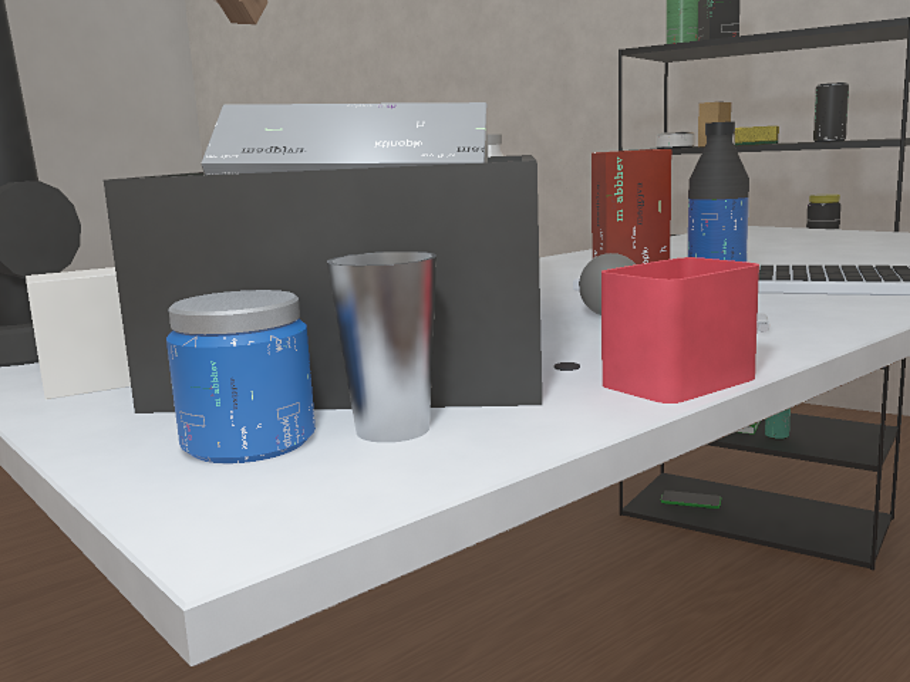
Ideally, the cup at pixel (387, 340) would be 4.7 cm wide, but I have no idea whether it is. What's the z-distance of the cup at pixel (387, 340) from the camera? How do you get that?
Real size ≈ 5.6 cm
Endpoints: (341, 347), (431, 347)
Size in pixels = 431 − 341 = 90 px
Focal length ≈ 840 px
Distance from the camera = focal length × real size / size in pixels = 840 × 5.6 / 90 = 52.3 cm
